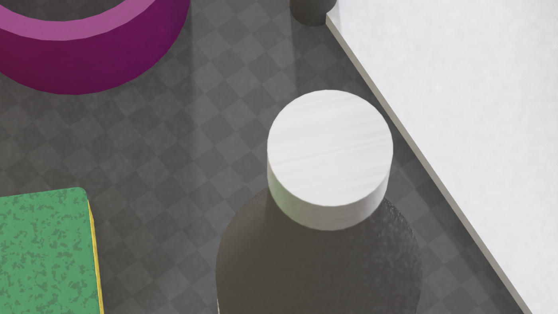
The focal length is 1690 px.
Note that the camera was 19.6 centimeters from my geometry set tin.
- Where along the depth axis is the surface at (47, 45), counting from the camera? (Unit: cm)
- 62 centimeters
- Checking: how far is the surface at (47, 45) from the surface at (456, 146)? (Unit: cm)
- 15.9 centimeters
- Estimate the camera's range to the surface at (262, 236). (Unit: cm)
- 45.3 centimeters
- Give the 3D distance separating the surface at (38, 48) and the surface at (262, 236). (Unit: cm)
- 20 centimeters
